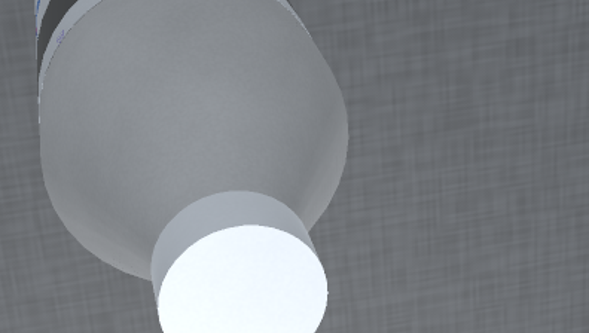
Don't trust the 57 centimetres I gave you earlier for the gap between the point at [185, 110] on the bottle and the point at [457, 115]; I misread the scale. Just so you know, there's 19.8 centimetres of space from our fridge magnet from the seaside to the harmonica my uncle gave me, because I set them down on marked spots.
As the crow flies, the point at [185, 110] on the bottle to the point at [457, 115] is 22.1 centimetres.
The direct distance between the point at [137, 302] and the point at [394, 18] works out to 13.9 centimetres.
